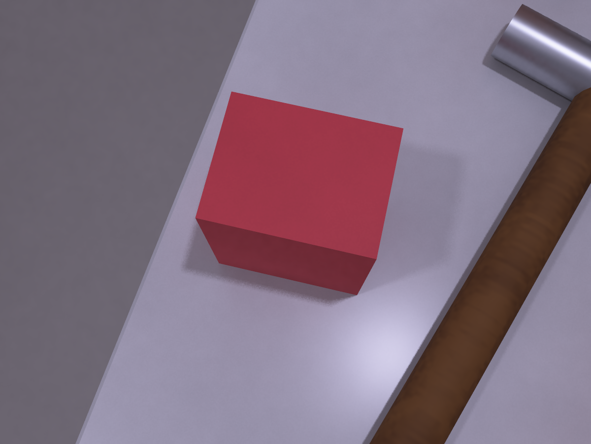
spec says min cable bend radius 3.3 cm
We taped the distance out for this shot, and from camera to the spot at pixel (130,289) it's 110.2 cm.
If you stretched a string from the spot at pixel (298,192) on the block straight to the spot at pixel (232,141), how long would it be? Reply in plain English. 3 cm
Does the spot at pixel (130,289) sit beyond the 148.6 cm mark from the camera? No.
